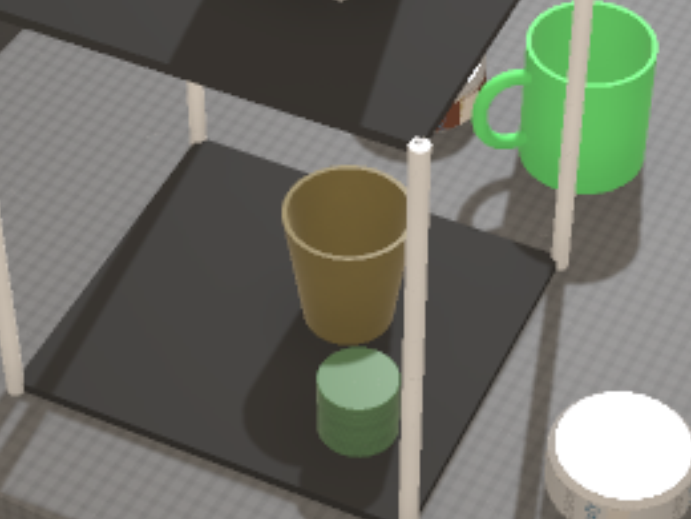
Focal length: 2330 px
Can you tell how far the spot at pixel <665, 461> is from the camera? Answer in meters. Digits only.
1.299
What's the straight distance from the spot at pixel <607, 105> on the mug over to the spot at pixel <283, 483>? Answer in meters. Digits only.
0.318
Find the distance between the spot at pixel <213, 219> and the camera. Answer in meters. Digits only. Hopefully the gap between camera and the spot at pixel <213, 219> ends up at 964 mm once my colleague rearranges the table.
1.469
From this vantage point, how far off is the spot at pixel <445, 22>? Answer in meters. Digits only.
1.151
